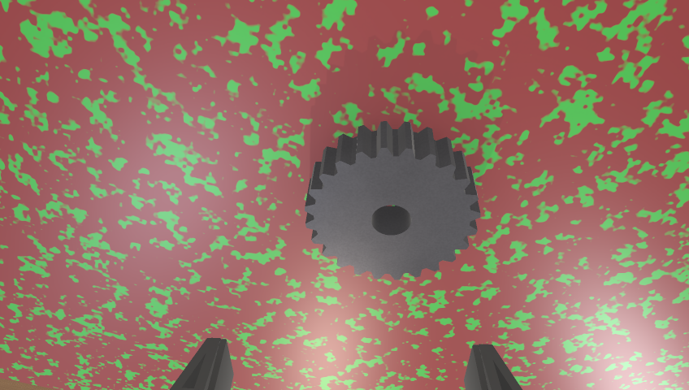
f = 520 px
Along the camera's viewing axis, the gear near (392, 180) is 0.172 m out.
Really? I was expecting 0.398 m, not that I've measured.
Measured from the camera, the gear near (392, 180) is 0.172 m away.
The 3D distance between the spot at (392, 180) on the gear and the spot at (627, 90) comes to 0.079 m.
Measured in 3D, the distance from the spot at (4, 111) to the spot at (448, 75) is 0.154 m.
